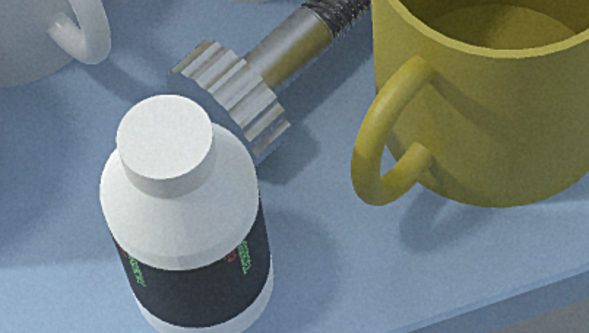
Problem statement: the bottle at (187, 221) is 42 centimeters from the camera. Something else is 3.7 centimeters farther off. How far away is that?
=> 45.7 centimeters
